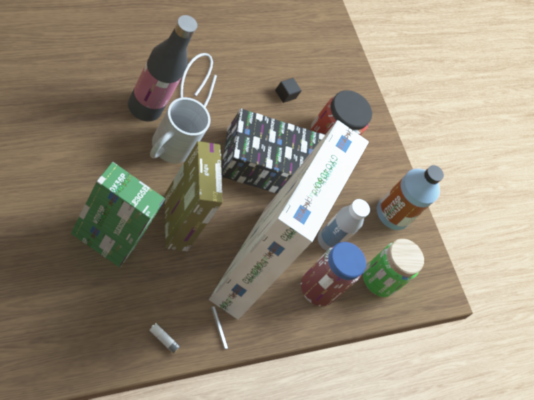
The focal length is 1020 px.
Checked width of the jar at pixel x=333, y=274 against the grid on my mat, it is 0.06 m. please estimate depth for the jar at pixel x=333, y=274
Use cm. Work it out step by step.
Actual span ≈ 6.0 cm, as given
Edge pixels: (319, 259), (347, 288)
Span in the image = √((347 − 319)² + (288 − 259)²) = 40 px
Depth = focal length × actual span / span in the image = 1020 × 6.0 / 40 = 153.0 cm
